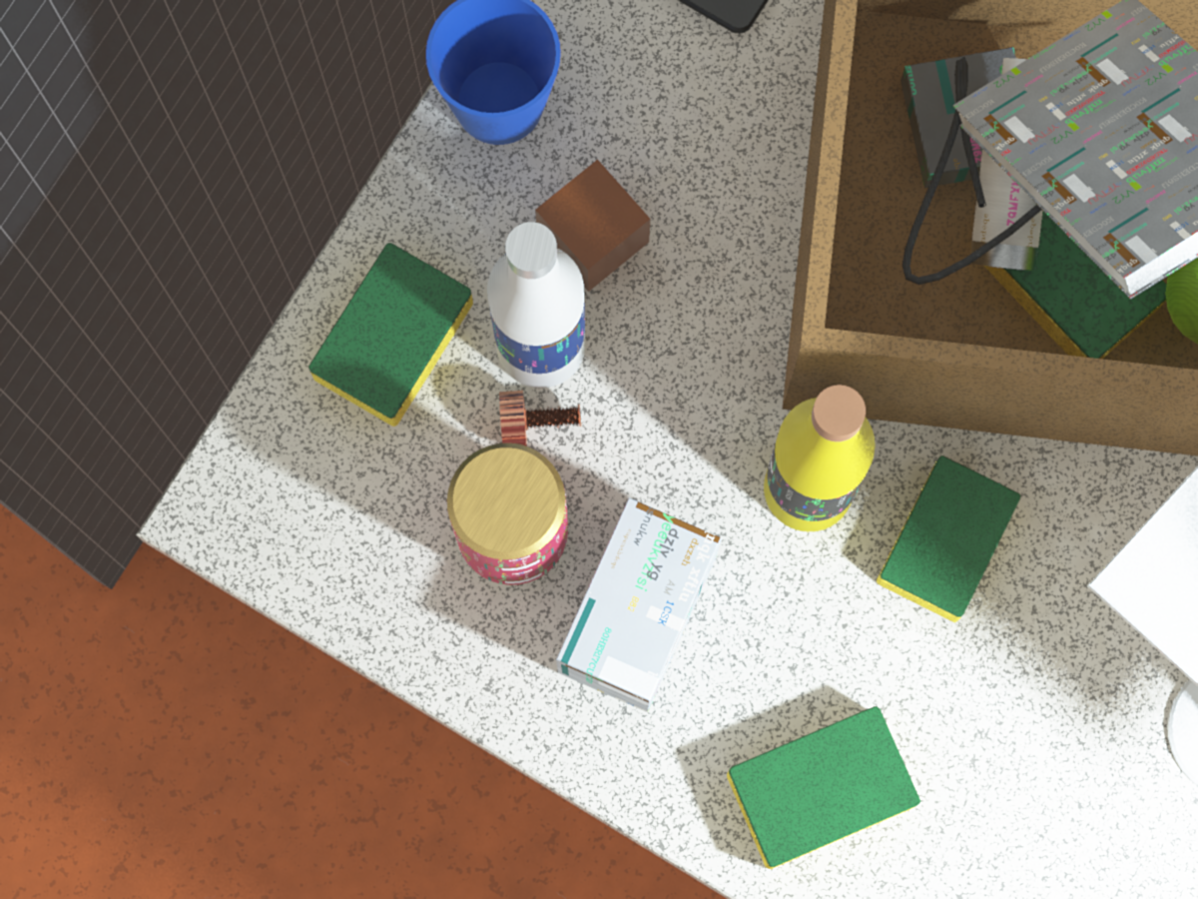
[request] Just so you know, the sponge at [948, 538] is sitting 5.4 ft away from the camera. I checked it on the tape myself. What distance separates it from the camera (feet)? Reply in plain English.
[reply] No need to estimate: it's 5.4 ft.
